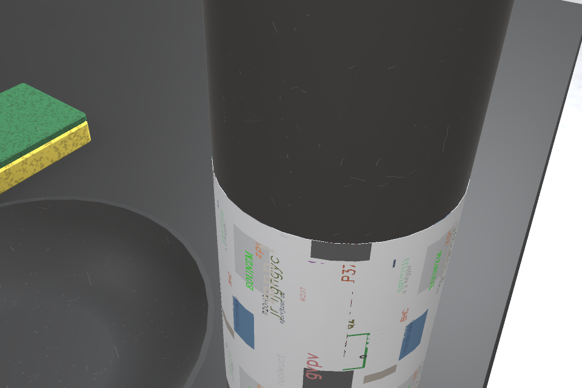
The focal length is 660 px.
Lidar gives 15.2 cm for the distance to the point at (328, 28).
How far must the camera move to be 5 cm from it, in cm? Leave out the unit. 10.2
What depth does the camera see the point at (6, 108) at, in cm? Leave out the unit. 48.3
